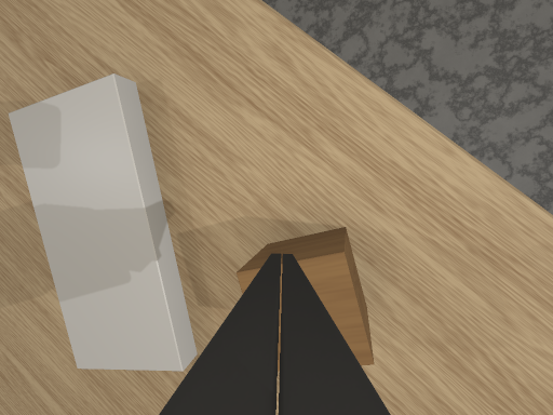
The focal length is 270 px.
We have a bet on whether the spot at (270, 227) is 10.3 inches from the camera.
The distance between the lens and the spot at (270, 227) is 7.7 inches.
